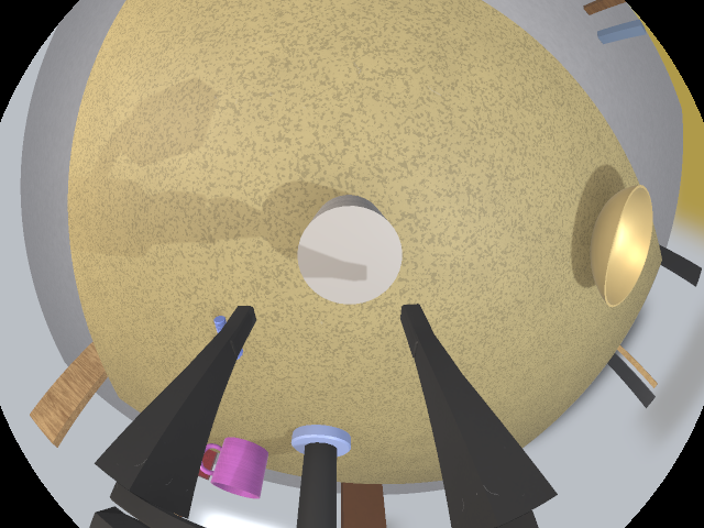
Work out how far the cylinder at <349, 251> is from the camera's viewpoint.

120 mm

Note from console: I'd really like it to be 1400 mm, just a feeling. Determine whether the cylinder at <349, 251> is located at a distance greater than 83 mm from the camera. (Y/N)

Y

